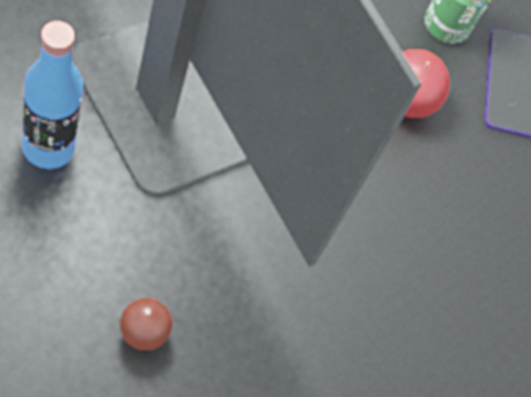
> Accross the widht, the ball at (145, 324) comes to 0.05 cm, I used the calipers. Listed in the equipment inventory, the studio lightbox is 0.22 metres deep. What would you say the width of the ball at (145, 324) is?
Roughly 0.05 metres. The 0.05 cm figure must have the wrong number or unit.
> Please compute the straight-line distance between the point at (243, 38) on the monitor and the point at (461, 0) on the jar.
0.43 metres
